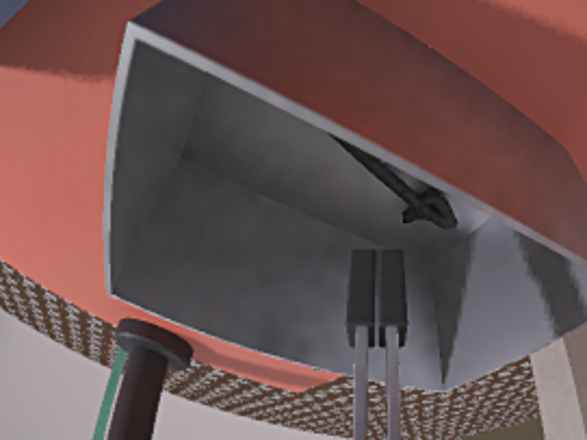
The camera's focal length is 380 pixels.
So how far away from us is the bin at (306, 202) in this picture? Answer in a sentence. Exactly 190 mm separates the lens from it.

Seen from the camera, the bin at (306, 202) lies at a depth of 190 mm.

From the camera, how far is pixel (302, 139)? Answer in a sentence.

The scene depth at pixel (302, 139) is 162 mm.

